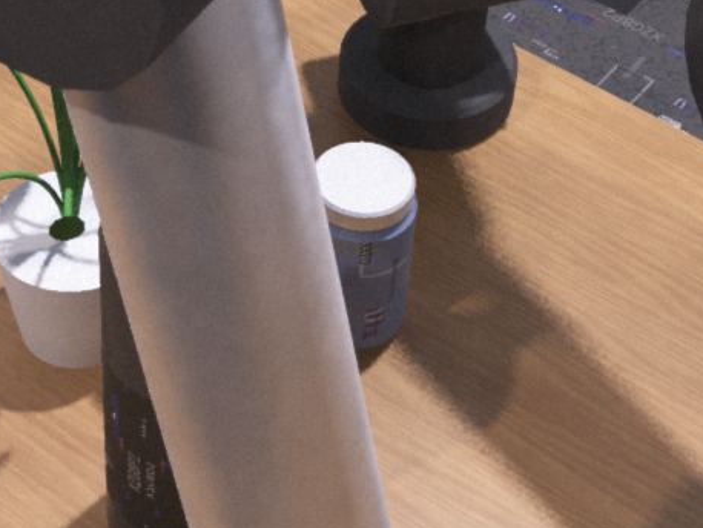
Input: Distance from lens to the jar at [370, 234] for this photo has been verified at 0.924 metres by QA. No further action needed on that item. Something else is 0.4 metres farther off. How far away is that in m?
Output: 1.324 metres.
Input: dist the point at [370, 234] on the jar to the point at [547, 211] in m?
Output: 0.149 metres.
